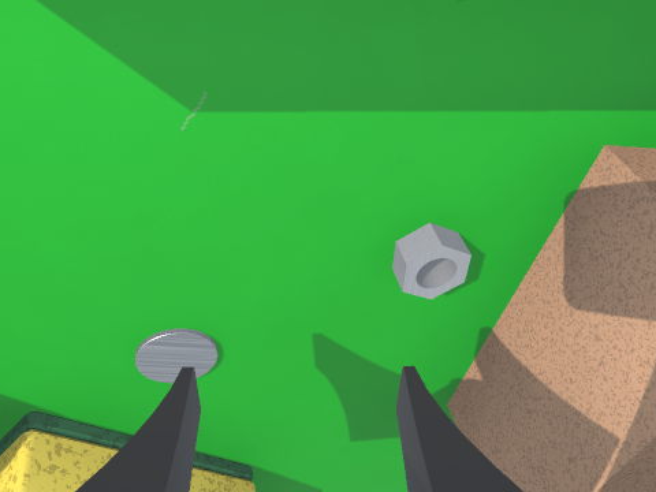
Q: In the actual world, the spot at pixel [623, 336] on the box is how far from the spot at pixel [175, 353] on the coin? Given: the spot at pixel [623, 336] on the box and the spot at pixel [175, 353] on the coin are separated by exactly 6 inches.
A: 6 inches
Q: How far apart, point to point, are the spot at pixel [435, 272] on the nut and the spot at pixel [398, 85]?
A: 3 inches
